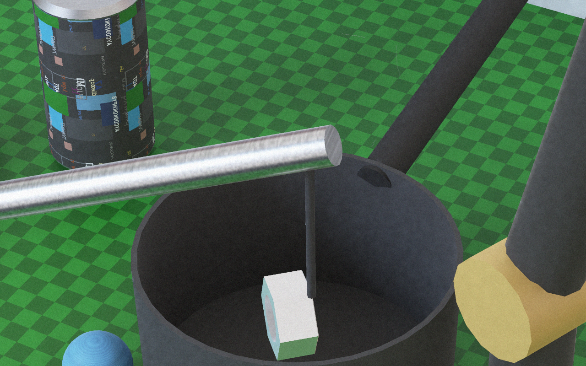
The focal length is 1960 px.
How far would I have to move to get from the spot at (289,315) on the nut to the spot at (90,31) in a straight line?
Roughly 50 centimeters.
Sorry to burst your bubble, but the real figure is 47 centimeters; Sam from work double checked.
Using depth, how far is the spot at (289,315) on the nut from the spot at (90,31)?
It comes to 47 centimeters.
